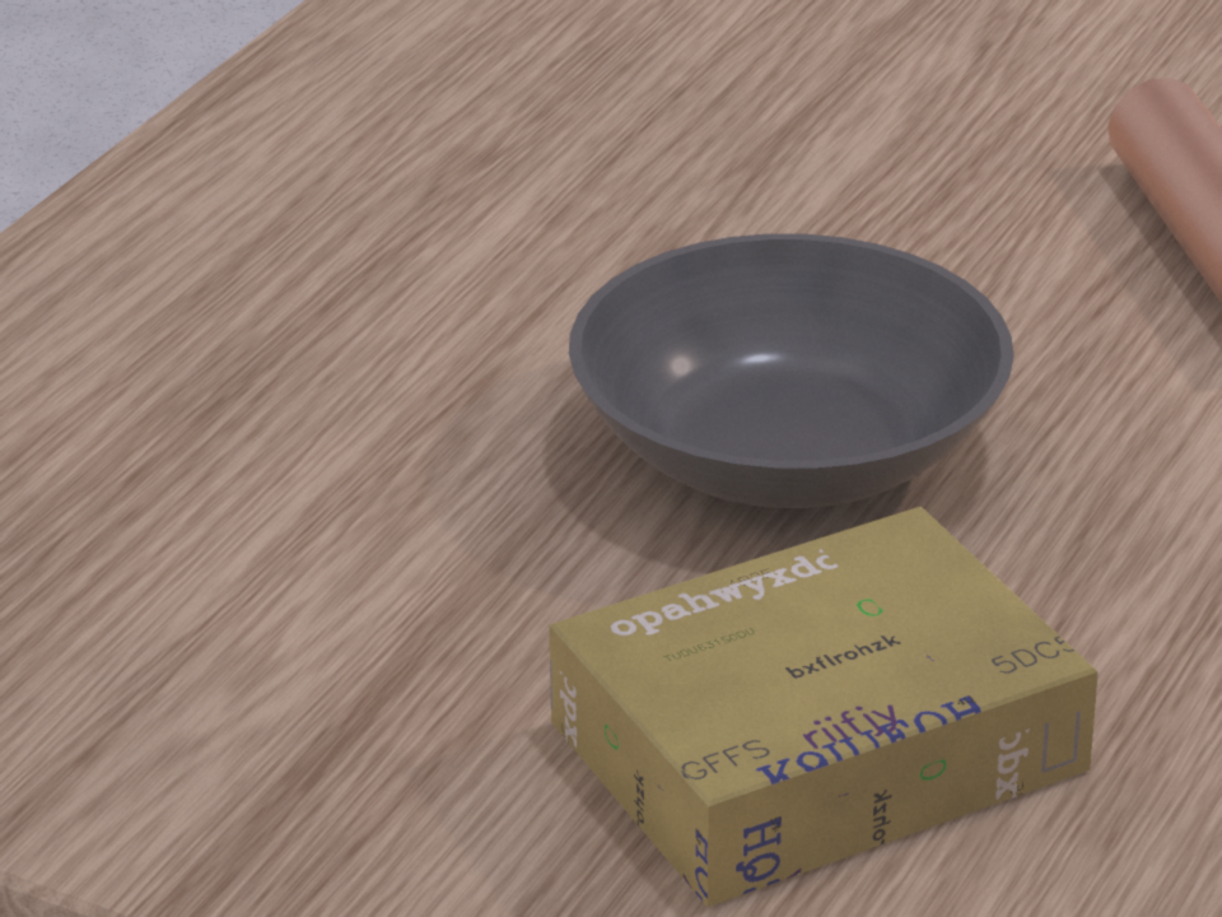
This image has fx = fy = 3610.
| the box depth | 745 mm |
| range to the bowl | 896 mm |
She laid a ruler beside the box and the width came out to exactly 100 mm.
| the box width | 100 mm |
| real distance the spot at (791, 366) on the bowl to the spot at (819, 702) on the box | 168 mm |
